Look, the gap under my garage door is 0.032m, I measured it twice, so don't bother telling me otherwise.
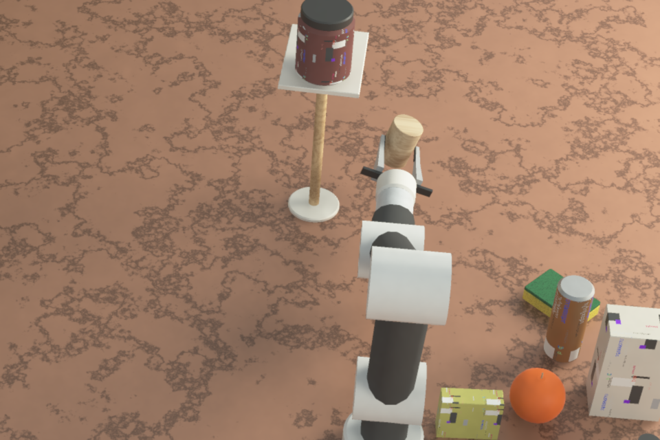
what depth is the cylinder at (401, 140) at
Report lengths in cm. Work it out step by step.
Real size ≈ 4.7 cm
Edge pixels: (386, 134), (413, 148)
Apparent size = sqrt((413 - 386)^2 + (148 - 134)^2) = 30 px
Focal length ≈ 1490 px
Distance from the camera = focal length * real size / apparent size = 1490 * 4.7 / 30 = 233.4 cm
